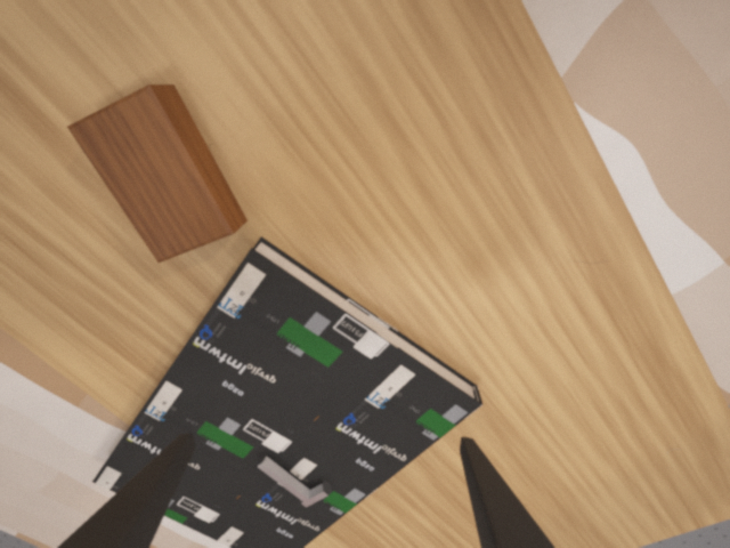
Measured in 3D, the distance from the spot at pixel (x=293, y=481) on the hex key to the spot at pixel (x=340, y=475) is 2.5 cm.
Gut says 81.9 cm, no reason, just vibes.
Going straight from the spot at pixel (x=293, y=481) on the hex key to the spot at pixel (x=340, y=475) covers 2.5 cm.
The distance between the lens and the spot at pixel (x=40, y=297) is 18.8 cm.
